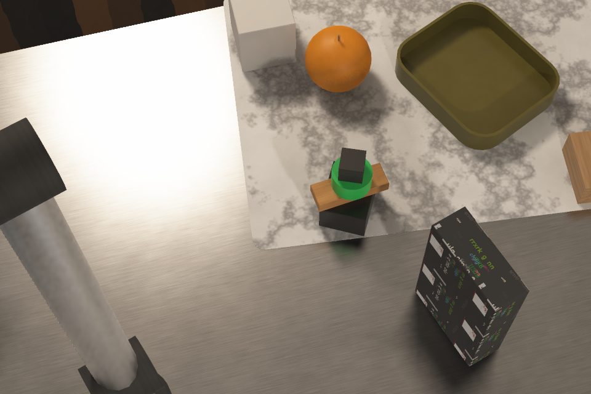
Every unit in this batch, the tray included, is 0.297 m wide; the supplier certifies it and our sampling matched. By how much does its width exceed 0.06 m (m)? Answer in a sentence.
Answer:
That would be 0.237 m.
